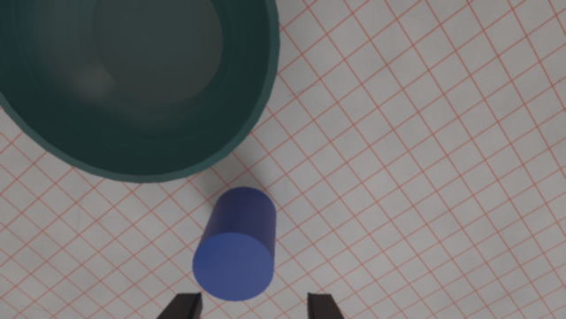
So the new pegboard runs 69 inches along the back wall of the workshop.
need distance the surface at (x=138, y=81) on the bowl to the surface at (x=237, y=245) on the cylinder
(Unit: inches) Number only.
3

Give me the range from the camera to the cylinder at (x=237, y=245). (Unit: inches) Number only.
4.9

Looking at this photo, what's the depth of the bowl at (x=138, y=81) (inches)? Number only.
5.5

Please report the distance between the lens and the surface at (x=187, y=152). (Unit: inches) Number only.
5.1

